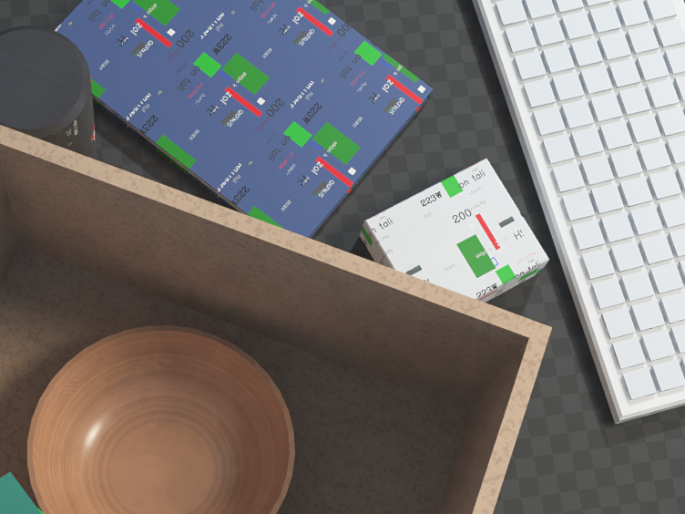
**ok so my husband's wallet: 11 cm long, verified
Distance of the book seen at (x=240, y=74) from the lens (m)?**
1.056

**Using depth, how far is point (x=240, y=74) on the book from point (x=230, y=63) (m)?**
0.009

